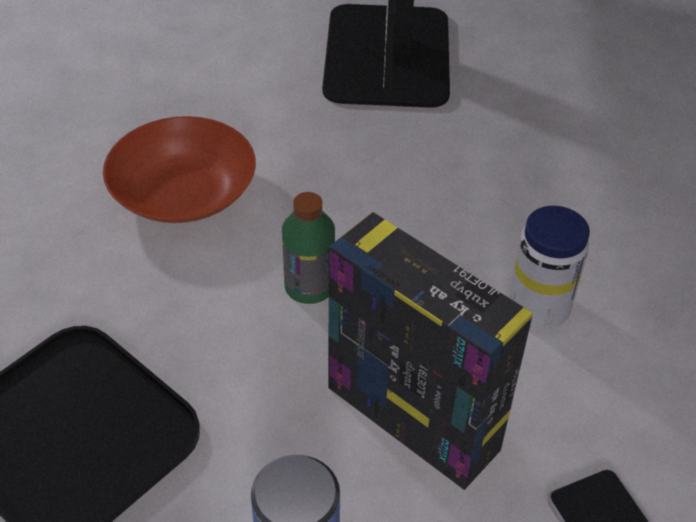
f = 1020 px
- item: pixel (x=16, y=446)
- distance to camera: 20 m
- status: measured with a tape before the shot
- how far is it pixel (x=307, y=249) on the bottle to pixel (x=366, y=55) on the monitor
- Roughly 0.448 m.
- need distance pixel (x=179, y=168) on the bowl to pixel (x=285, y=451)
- Roughly 0.423 m.
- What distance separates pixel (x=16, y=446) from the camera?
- About 0.991 m, going by the photo. Is 20 m a typo?
